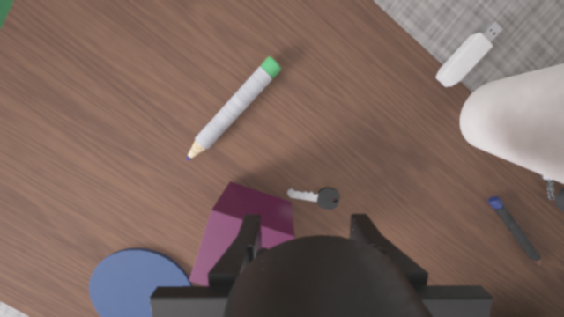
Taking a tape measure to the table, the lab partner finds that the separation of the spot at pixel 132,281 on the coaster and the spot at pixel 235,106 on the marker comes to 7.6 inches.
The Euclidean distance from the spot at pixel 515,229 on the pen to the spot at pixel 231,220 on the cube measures 9.6 inches.
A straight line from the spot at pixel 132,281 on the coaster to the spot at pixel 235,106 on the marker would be 7.6 inches long.
